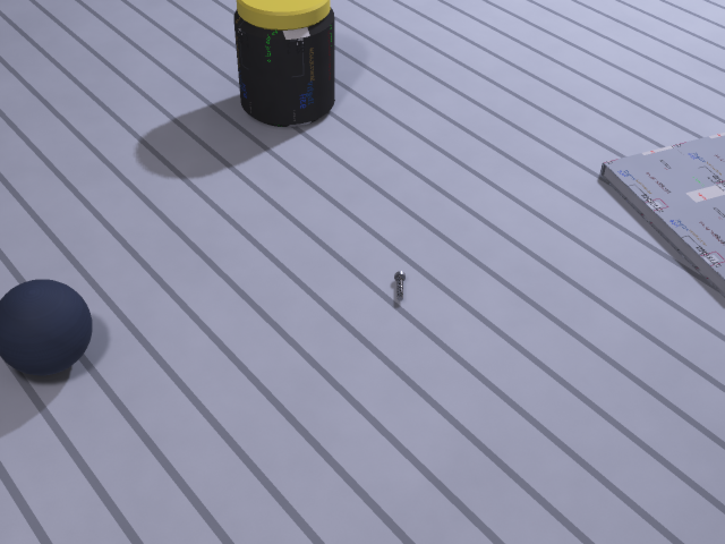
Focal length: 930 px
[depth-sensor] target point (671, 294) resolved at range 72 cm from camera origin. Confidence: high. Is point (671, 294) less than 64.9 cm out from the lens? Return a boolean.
False
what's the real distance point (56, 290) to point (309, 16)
Roughly 34.6 cm
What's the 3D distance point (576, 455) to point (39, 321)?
Roughly 36.1 cm
